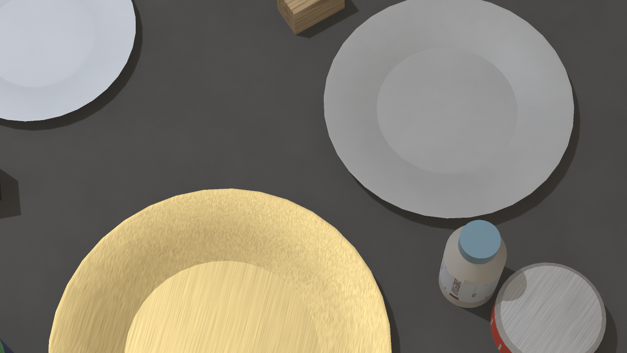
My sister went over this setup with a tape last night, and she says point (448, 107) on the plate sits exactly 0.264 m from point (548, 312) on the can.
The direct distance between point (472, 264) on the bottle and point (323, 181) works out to 0.222 m.
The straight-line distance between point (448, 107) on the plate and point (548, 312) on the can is 0.264 m.
